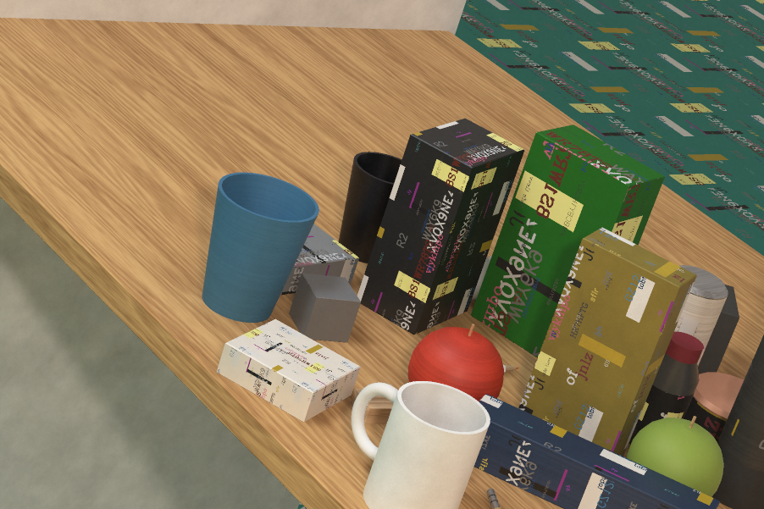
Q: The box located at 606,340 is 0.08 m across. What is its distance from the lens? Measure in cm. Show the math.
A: True size ≈ 8.0 cm (given)
Edge pixels: (553, 317), (661, 361)
Size in pixels = √((661 - 553)² + (361 - 317)²) = 117 px
Focal length ≈ 2100 px
Depth = focal length · true size / size in pixels = 2100 · 8.0 / 117 = 143.6 cm
